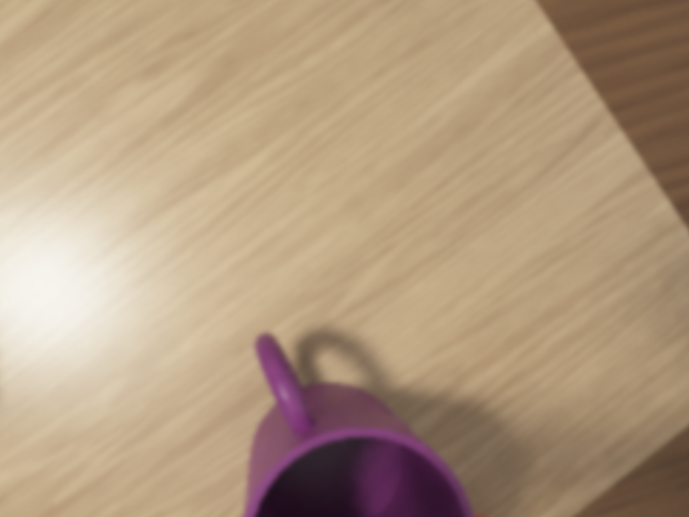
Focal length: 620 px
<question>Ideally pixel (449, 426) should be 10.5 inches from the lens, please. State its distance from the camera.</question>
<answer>roughly 12.6 inches</answer>
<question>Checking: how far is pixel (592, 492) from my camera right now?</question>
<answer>roughly 12.9 inches</answer>
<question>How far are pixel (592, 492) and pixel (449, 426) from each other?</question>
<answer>roughly 3.5 inches</answer>
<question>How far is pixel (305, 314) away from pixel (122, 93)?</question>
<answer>roughly 5.5 inches</answer>
